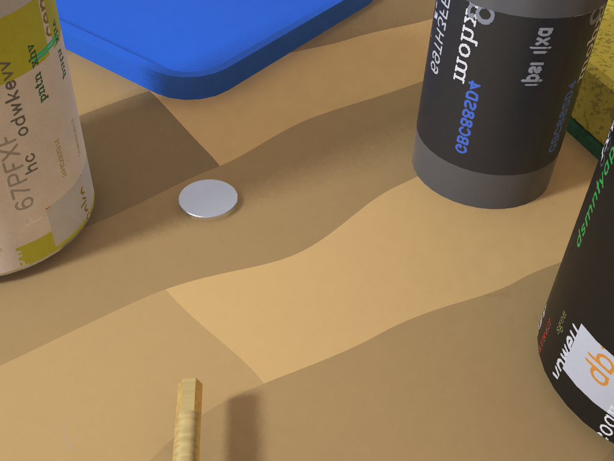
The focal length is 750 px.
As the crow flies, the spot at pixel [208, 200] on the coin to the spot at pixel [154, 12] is 14 centimetres.
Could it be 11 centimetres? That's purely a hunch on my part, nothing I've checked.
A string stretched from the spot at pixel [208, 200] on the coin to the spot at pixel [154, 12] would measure 14 centimetres.
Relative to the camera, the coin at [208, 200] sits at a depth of 26 centimetres.
